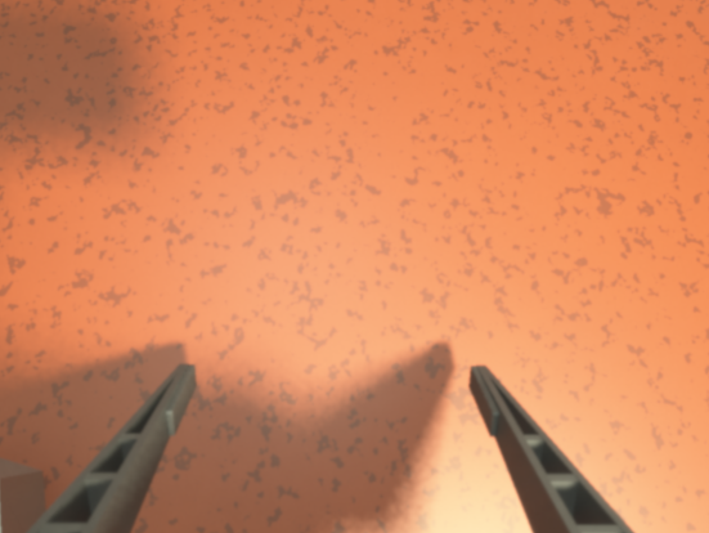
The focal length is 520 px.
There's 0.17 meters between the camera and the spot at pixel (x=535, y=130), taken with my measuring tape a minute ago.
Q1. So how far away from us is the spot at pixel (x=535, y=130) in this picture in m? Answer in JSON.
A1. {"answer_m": 0.17}

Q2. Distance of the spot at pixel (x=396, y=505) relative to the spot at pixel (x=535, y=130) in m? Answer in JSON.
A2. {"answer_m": 0.121}

